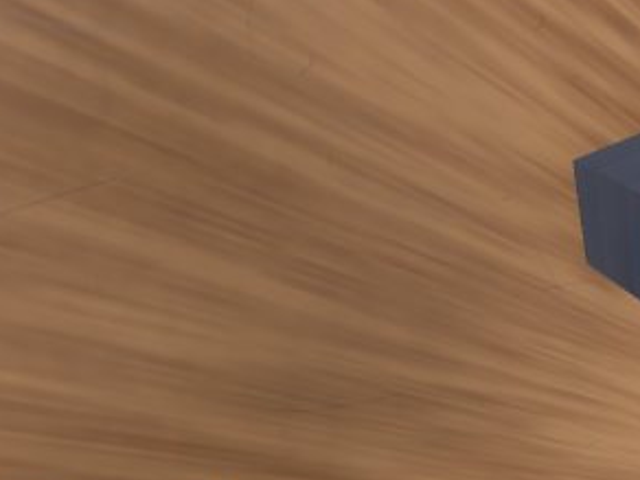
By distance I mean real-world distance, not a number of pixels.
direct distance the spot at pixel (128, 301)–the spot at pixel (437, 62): 9.1 cm
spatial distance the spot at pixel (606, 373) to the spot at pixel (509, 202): 8.5 cm
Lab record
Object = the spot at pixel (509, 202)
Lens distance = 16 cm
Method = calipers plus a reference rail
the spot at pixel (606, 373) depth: 19.3 cm
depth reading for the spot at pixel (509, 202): 16 cm
